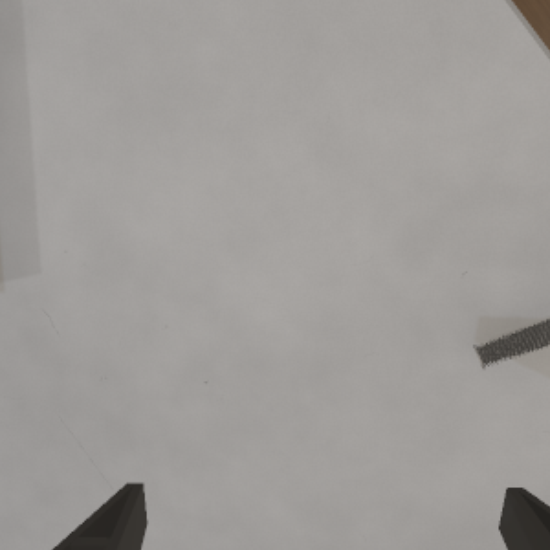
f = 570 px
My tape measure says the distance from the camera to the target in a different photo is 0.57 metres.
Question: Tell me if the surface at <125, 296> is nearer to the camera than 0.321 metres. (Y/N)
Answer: Y

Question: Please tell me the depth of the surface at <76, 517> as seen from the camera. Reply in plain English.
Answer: 0.277 metres from the camera.

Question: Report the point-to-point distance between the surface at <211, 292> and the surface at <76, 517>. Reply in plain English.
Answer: Looks like 0.145 metres.

